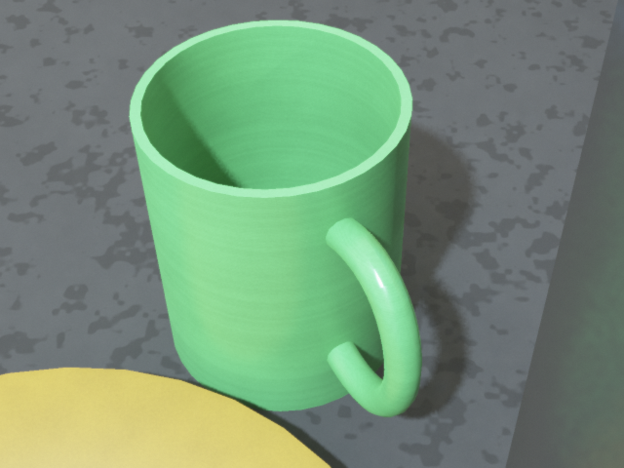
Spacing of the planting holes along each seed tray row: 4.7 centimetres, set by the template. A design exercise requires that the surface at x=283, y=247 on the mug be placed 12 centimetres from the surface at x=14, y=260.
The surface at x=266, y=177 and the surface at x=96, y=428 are 10.3 centimetres apart.
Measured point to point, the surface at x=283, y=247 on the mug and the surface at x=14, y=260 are 14.5 centimetres apart.
